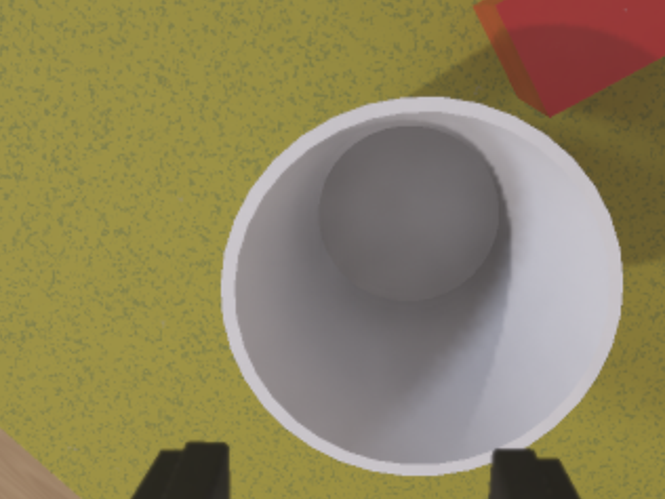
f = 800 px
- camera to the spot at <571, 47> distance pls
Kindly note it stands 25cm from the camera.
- 25cm
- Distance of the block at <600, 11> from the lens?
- 25cm
